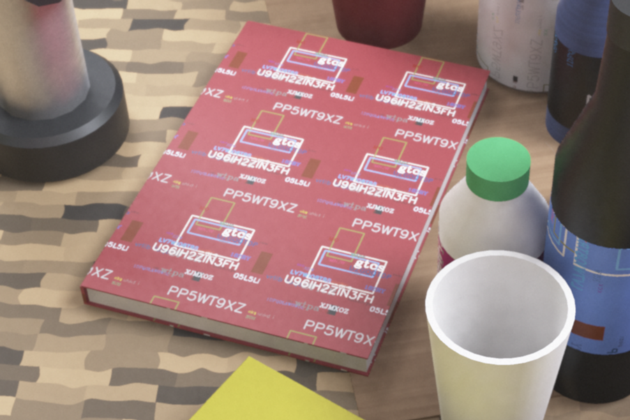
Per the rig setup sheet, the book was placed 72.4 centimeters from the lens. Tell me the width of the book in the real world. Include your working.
Distance ≈ 72.4 cm (as stated)
Opposite edges: (173, 139), (423, 244)
Span in the image = √((423 − 173)² + (244 − 139)²) = 271 px
Focal length ≈ 1420 px
Actual span = distance × span in the image / focal length = 72.4 × 271 / 1420 = 13.8 cm
